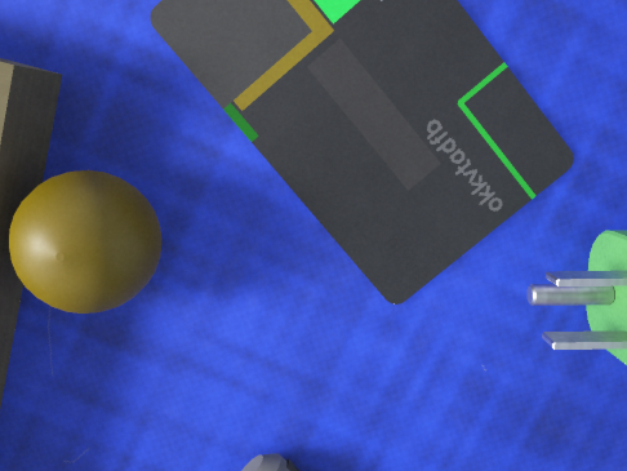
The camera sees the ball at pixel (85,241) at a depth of 11.5 cm.
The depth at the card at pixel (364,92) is 13.7 cm.
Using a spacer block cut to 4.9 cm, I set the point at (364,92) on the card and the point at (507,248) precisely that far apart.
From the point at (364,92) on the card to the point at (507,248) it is 4.9 cm.
